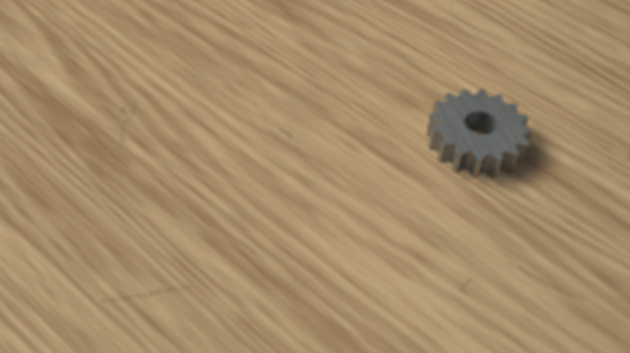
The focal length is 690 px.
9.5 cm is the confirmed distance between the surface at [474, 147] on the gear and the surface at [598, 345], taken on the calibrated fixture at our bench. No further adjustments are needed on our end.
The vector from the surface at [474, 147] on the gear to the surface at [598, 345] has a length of 9.5 cm.
